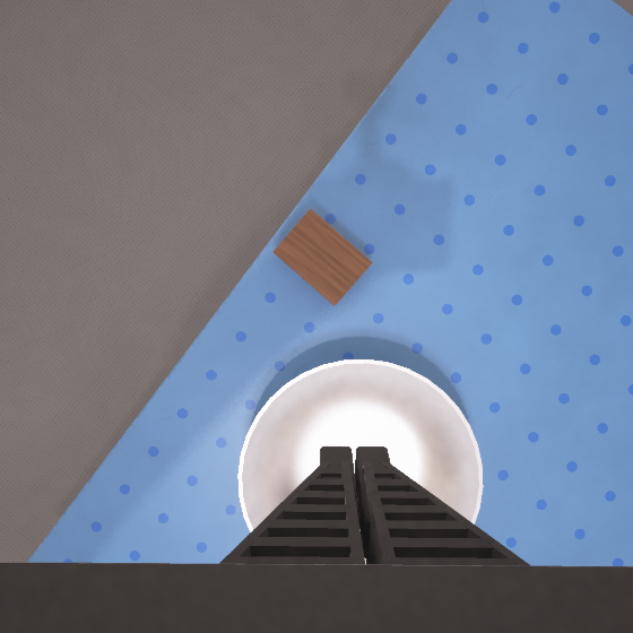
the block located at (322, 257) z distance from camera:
15.2 in
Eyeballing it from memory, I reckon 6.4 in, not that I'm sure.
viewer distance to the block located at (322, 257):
15.2 in
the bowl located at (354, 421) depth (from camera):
16.2 in
